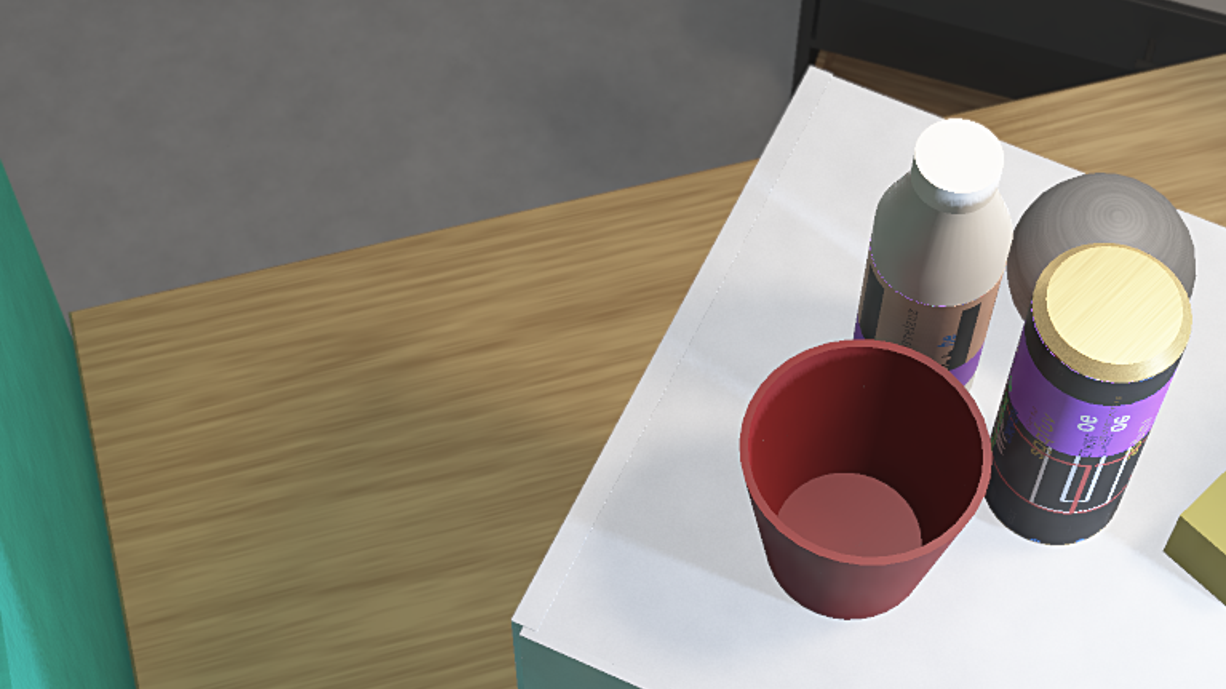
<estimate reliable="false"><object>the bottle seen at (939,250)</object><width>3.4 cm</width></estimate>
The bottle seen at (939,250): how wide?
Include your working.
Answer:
Depth ~ 80.6 cm
Opposite edges: (873, 230), (1004, 265)
Apparent span = sqrt((1004 - 873)**2 + (265 - 230)**2) = 136 px
Focal length ~ 2320 px
Physical span = depth * apparent span / focal length = 80.6 * 136 / 2320 = 4.7 cm
